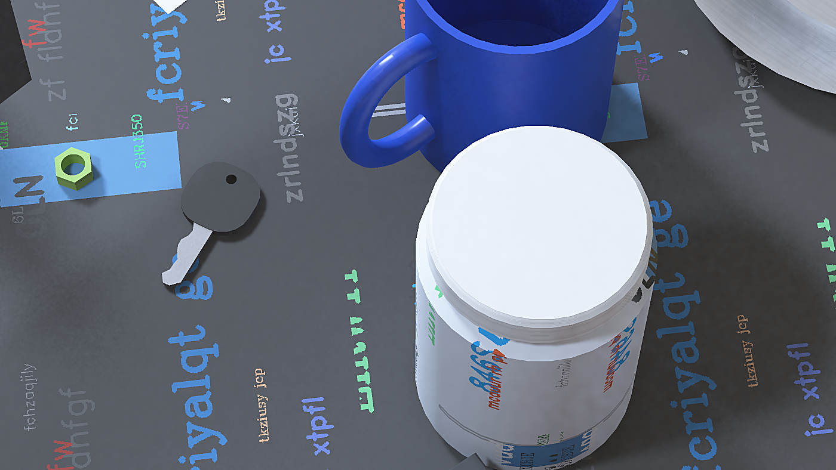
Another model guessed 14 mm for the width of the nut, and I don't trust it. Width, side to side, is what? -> About 13 mm
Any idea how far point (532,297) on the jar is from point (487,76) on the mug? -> About 107 mm
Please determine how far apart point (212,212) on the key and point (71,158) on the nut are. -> About 57 mm
